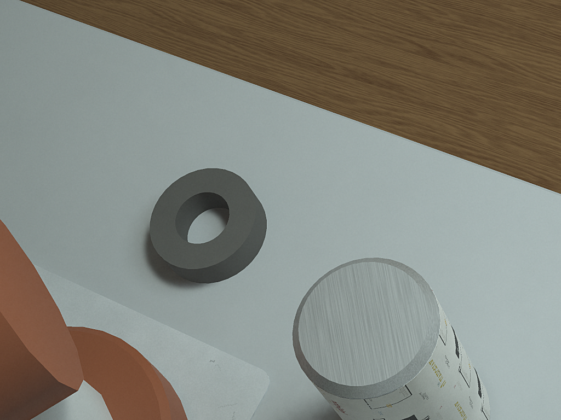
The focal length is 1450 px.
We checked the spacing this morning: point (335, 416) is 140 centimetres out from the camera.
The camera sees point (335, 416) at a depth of 140 centimetres.
